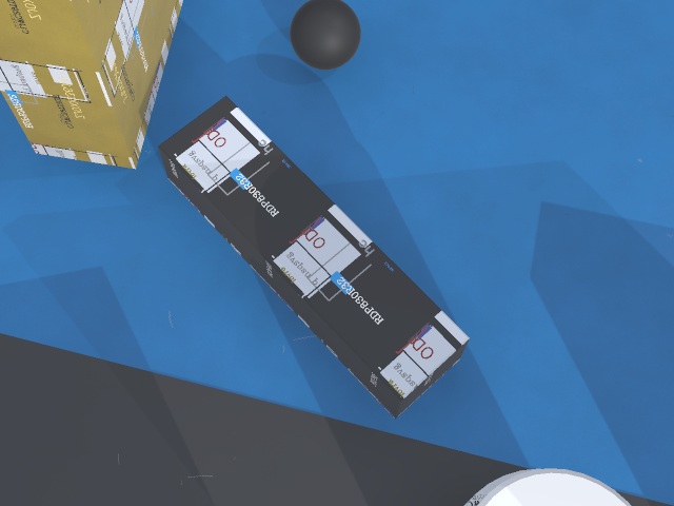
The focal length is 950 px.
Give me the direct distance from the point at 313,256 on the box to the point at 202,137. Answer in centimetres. 8.6 cm
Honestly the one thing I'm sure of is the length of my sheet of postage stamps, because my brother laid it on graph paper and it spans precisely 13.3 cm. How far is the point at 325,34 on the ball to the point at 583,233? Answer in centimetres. 17.4 cm
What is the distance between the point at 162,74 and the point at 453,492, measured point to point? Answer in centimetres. 28 cm
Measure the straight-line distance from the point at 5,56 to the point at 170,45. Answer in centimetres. 13.1 cm
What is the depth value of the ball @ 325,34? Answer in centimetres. 51 cm
